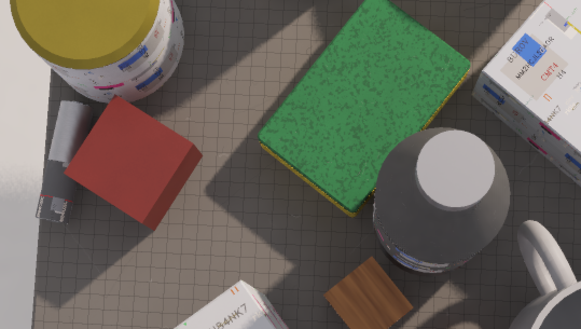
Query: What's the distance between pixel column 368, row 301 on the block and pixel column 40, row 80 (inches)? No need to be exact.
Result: Approximately 41 inches
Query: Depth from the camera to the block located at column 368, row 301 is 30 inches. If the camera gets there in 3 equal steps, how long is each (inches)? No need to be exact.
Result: 10 inches
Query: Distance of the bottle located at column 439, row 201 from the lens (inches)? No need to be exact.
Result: Approximately 23 inches
